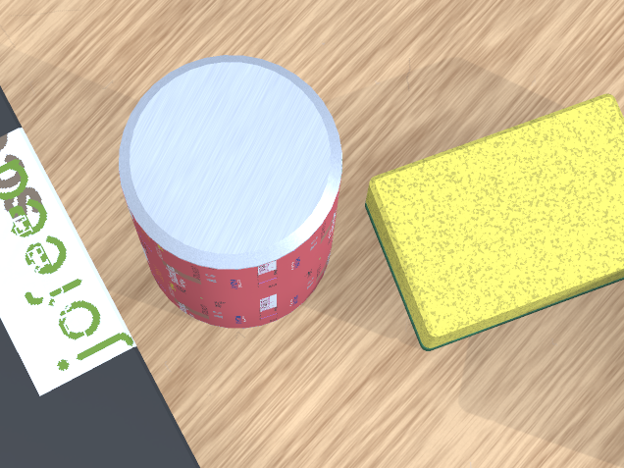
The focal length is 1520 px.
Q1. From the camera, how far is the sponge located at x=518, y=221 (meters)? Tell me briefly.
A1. Roughly 0.575 m from the viewpoint.

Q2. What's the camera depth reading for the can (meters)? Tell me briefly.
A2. The can sits about 0.497 m away.

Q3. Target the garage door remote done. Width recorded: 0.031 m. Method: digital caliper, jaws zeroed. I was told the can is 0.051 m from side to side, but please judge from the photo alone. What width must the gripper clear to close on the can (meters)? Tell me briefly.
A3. Maybe 0.072 m.

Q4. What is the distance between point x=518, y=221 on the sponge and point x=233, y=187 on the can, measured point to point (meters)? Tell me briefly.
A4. 0.13 m or so.

